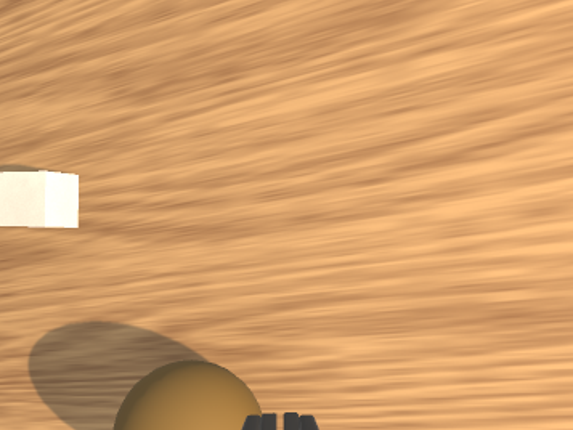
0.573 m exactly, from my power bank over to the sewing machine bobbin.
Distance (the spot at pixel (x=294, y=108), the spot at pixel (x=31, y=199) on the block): 0.149 m
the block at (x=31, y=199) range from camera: 0.352 m
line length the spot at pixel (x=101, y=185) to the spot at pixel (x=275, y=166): 0.105 m
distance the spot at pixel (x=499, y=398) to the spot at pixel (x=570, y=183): 0.089 m
